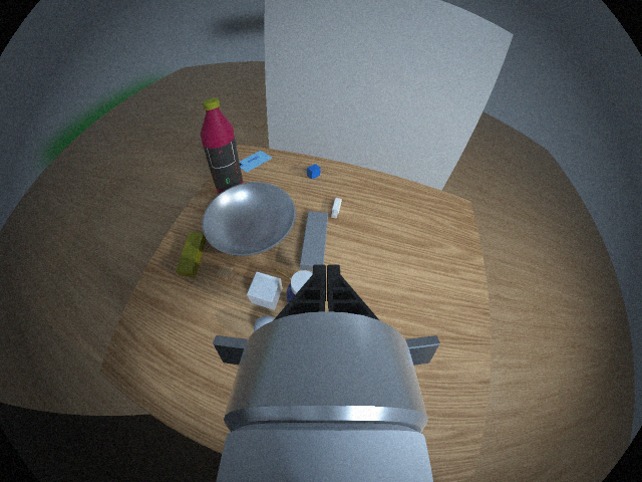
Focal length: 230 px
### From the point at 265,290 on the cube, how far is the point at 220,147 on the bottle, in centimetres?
Approximately 28.1 centimetres

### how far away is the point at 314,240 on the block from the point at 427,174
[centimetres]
Approximately 61.8 centimetres

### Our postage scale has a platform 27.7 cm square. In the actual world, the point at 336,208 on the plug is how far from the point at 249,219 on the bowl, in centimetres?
Approximately 18 centimetres

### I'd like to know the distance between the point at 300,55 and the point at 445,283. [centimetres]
Approximately 74 centimetres

